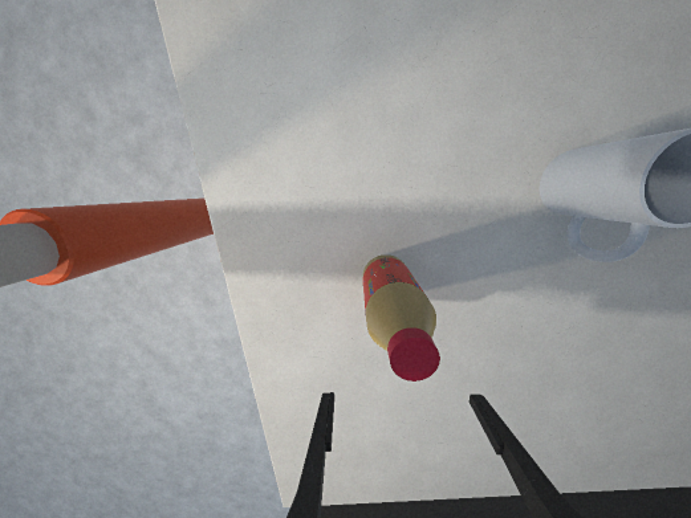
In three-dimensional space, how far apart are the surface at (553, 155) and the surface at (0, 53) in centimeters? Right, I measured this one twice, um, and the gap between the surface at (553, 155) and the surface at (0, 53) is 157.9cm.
157.9
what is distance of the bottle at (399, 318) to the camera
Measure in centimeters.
19.6
